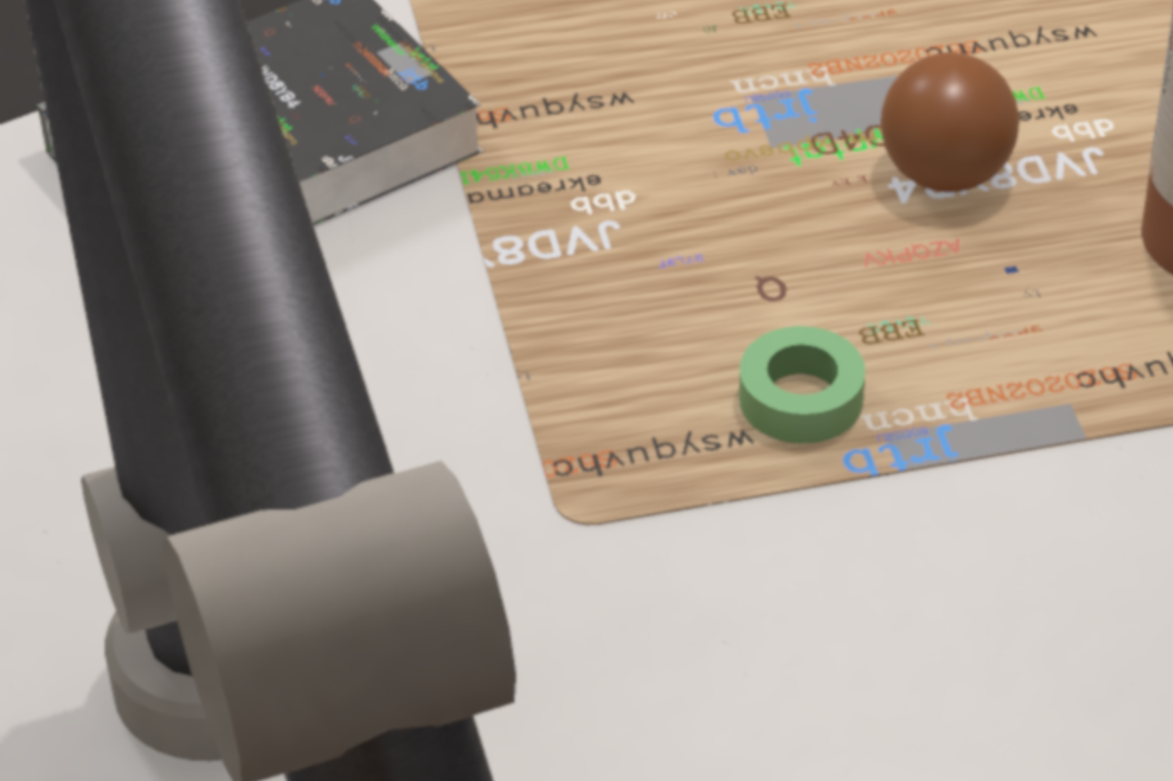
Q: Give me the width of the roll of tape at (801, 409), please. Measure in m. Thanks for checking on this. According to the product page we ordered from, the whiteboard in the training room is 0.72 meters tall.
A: 0.06 meters.
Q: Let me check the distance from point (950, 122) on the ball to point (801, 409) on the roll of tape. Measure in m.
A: 0.17 meters.
